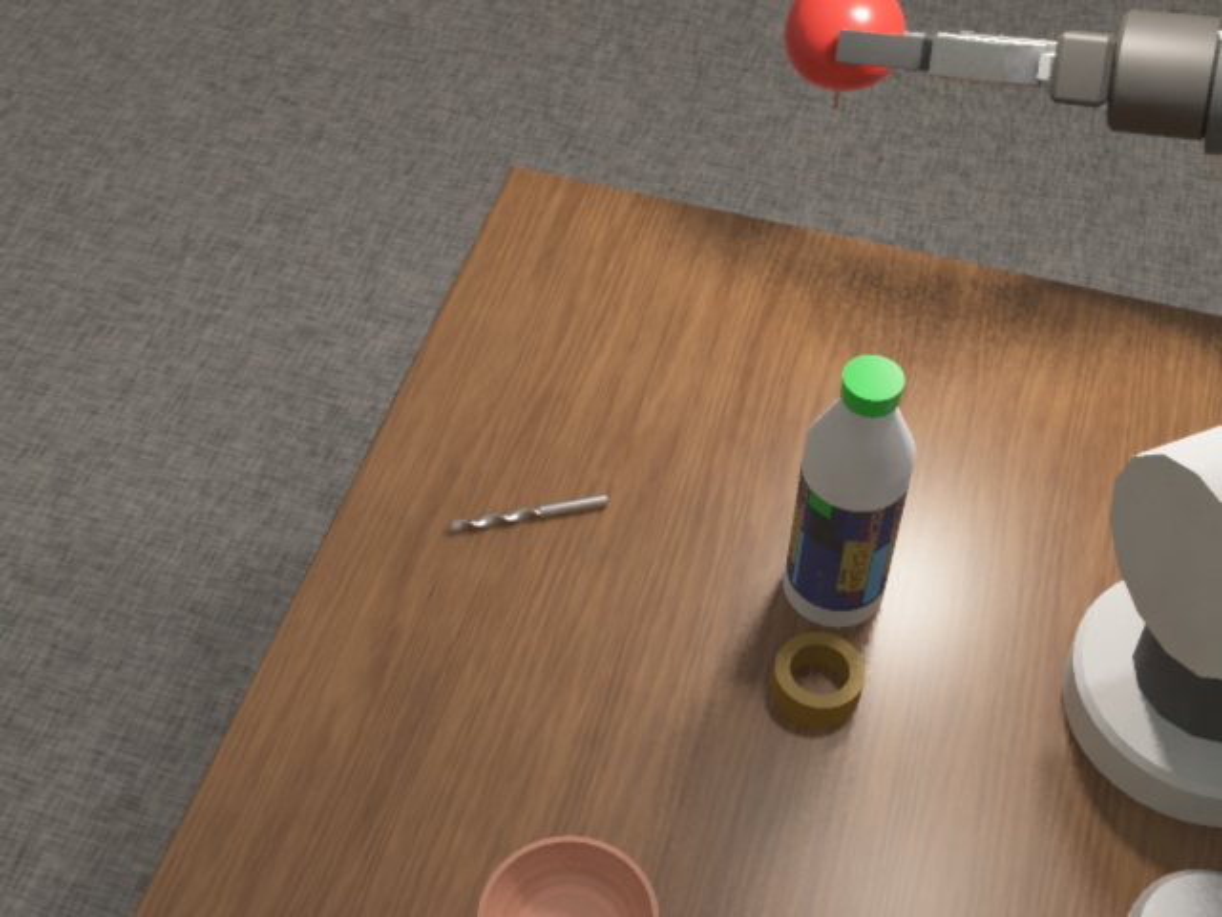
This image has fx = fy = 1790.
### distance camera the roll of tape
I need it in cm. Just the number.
93.4

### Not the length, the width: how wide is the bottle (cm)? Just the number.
5.5

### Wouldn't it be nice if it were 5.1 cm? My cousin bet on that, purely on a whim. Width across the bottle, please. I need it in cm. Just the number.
5.5

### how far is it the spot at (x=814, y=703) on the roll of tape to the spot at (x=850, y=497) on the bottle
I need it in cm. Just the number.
11.4

